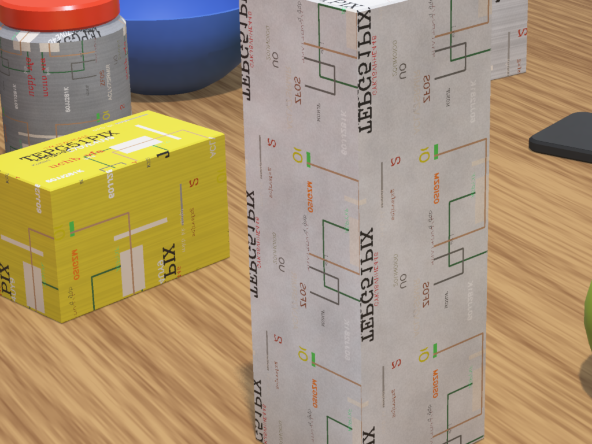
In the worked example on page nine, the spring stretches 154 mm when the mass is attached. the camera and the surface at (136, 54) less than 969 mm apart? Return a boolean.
false

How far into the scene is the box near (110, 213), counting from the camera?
844 mm

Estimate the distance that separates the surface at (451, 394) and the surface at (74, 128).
375 mm

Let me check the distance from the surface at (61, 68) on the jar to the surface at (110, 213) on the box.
162 mm

